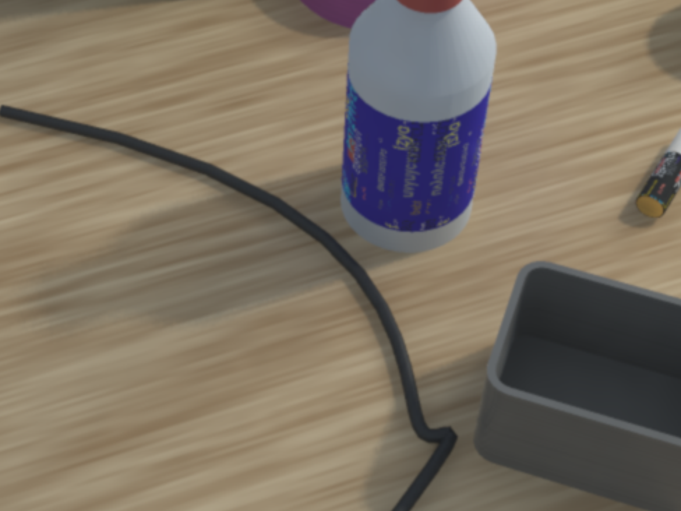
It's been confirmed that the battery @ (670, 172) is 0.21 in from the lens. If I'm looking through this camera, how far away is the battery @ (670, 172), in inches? It looks closer to 28.7 in, so I'd double-check that 0.21 in.
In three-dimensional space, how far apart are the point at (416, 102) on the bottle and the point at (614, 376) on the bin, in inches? 5.8 in
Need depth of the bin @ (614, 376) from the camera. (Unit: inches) 26.5 in
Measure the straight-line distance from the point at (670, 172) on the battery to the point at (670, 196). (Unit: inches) 0.5 in
